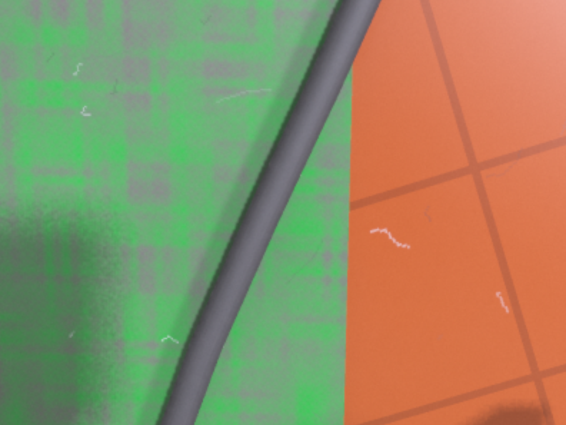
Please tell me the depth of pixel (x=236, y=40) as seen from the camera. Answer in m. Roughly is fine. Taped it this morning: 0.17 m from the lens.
0.17

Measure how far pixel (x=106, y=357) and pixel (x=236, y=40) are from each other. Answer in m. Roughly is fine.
0.07

